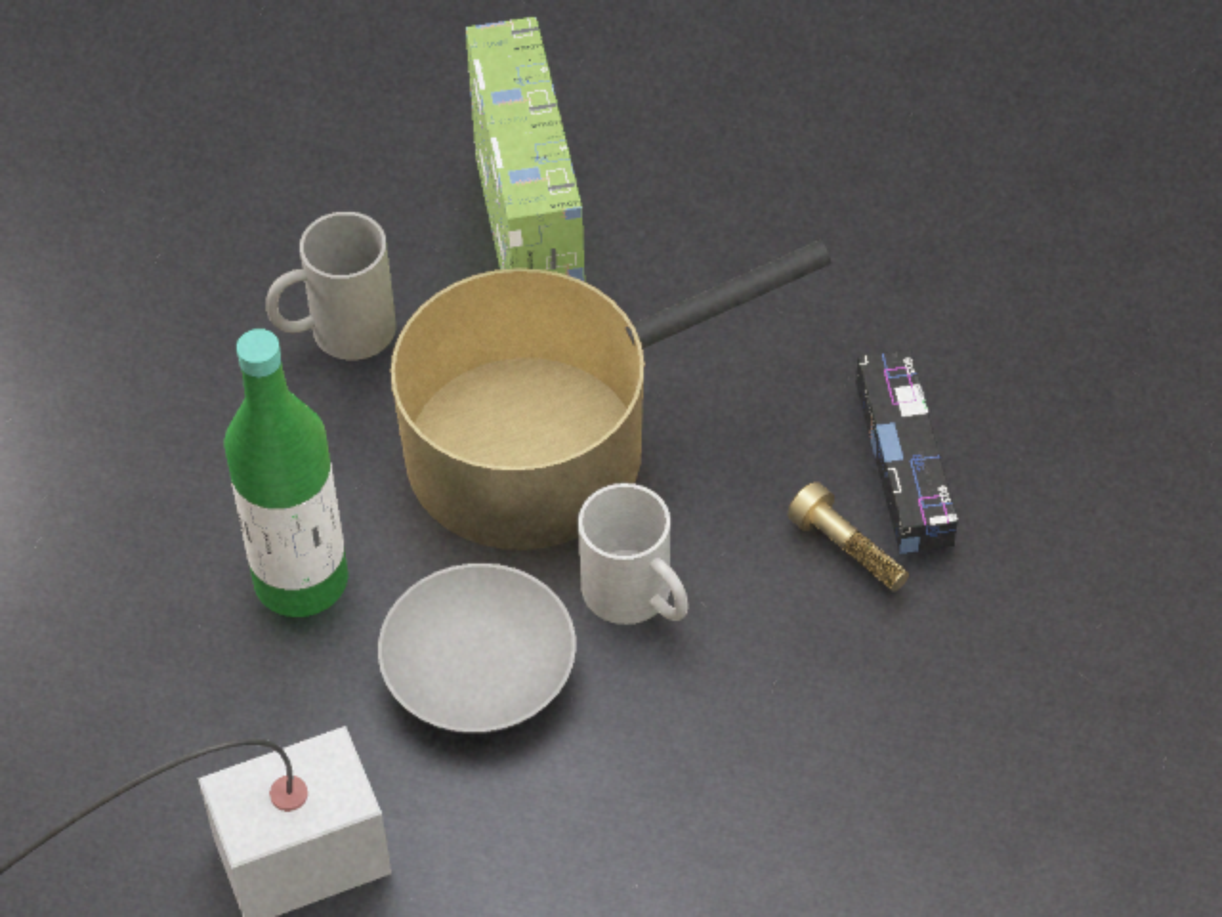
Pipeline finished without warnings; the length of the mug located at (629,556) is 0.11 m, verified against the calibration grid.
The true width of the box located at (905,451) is 0.05 m.
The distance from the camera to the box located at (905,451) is 2.34 m.
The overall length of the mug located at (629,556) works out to 0.11 m.
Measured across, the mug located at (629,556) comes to 0.07 m.
